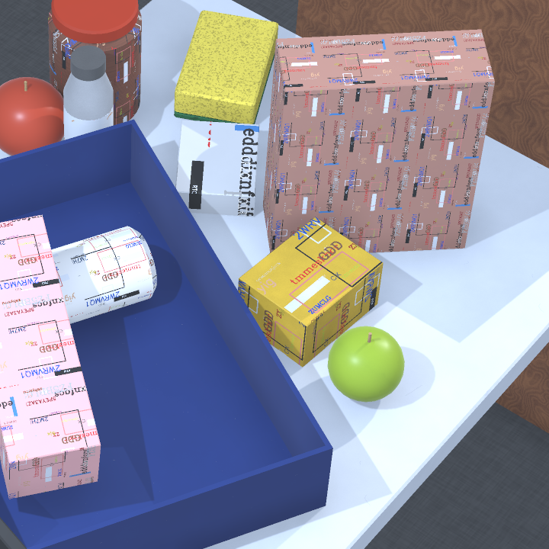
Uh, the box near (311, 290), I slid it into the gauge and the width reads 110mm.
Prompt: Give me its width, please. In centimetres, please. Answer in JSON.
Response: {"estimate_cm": 11}

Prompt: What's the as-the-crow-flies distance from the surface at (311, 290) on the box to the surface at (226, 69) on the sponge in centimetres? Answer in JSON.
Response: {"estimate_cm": 30}

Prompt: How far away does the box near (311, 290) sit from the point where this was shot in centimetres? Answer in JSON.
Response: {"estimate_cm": 192}

